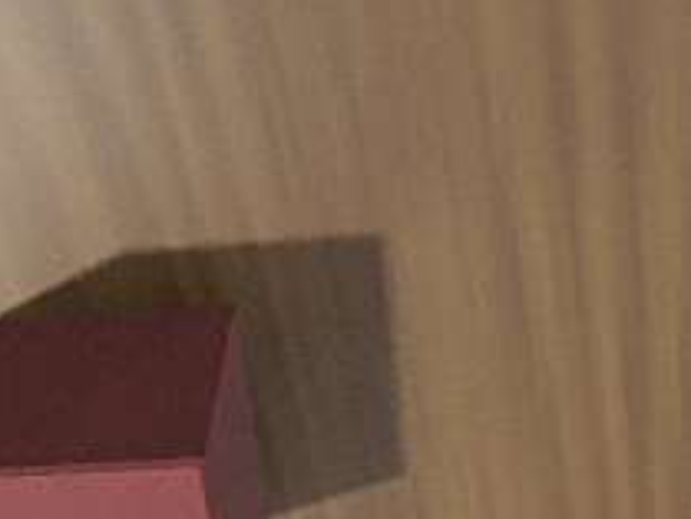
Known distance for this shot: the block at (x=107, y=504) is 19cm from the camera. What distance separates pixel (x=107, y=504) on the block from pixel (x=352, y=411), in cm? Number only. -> 5.9
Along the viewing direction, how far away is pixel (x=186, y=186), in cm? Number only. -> 21
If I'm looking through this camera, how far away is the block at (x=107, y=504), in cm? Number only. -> 19
